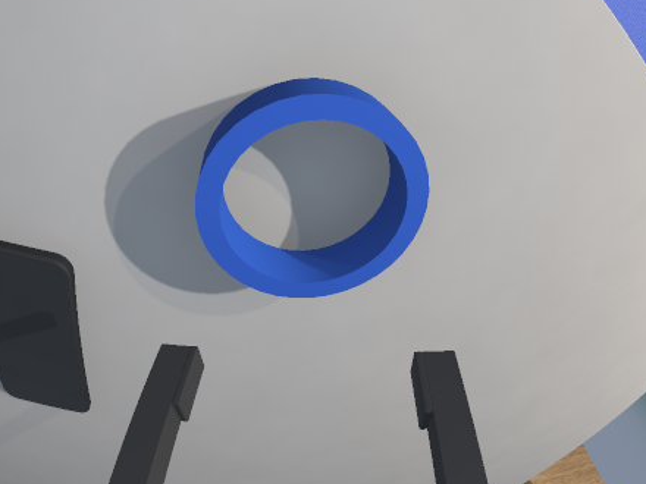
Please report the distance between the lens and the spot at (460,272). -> 0.229 metres.
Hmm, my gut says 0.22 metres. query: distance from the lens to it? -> 0.229 metres.
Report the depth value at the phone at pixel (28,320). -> 0.185 metres.
